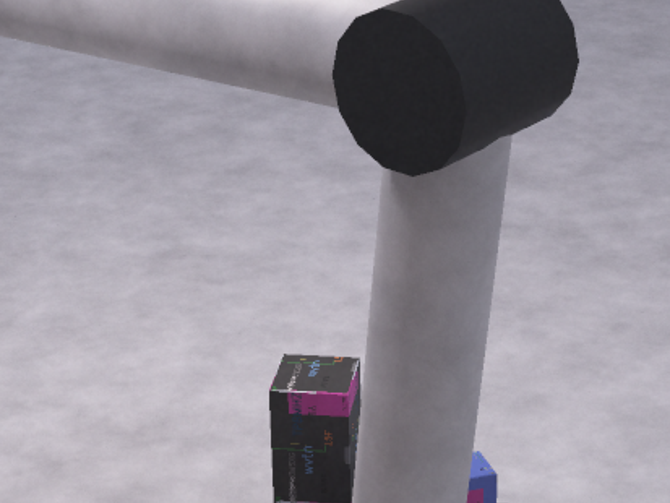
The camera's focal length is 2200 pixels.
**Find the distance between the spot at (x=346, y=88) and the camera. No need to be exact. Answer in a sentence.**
The camera is separated from the spot at (x=346, y=88) by 1.3 m.

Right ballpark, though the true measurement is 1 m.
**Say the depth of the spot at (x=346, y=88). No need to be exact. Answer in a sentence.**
Measured from the camera, the spot at (x=346, y=88) is 1 m away.

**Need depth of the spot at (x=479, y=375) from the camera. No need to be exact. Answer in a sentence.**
Relative to the camera, the spot at (x=479, y=375) sits at a depth of 1.1 m.

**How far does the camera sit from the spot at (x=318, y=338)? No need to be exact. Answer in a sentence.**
The camera is separated from the spot at (x=318, y=338) by 1.8 m.

